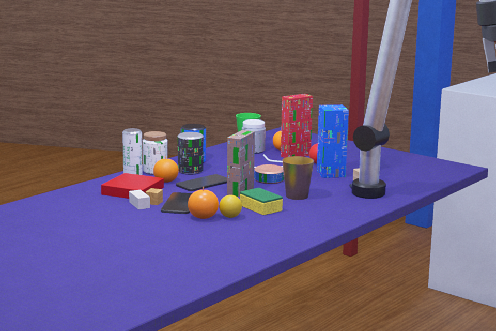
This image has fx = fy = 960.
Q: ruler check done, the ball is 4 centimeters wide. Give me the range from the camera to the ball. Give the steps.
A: True size ≈ 4.0 cm (from the question)
Edges: (219, 206), (241, 206)
Size in pixels = 241 - 219 = 22 px
Depth = focal length × true size / size in pixels = 960 × 4.0 / 22 = 174.5 cm
